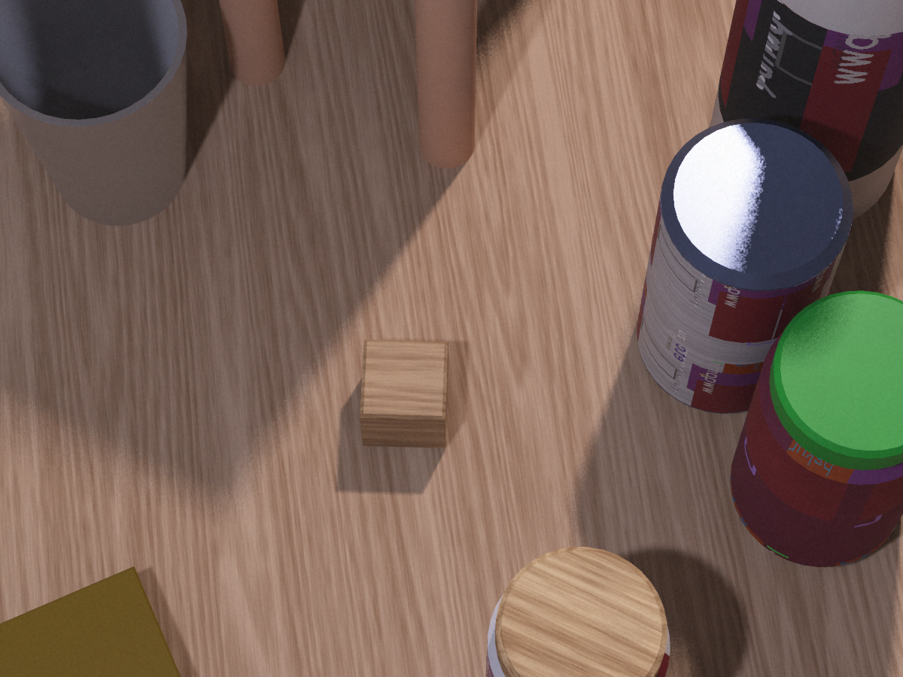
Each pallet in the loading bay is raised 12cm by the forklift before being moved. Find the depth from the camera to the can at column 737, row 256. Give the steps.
Physical span ≈ 6.5 cm
Edges: (652, 236), (827, 295)
Span in the image = √((827 - 652)² + (295 - 236)²) = 185 px
Focal length ≈ 2310 px
Distance = focal length · physical span / span in the image = 2310 · 6.5 / 185 = 81.2 cm
